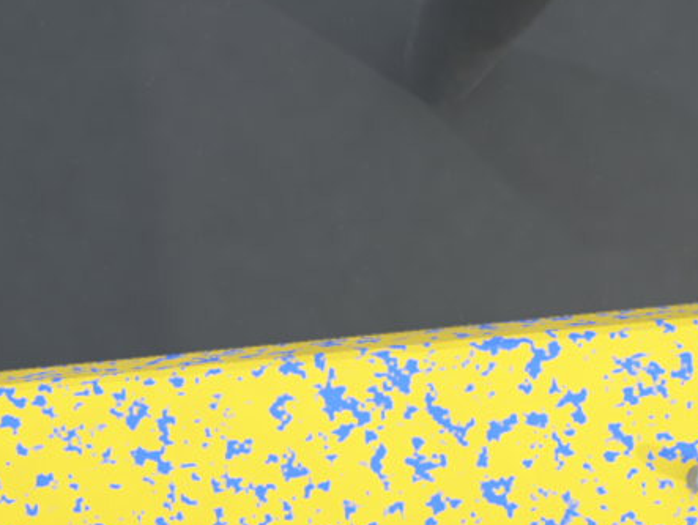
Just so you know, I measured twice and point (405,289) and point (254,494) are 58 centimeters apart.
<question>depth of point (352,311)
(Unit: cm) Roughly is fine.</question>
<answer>The depth is 77 centimeters.</answer>
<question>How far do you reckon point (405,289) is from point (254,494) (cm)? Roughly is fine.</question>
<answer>No need to estimate: it's 58 centimeters.</answer>
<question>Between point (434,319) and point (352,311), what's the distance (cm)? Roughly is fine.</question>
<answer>I get 8 centimeters.</answer>
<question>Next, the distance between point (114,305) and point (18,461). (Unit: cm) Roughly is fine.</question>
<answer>I get 60 centimeters.</answer>
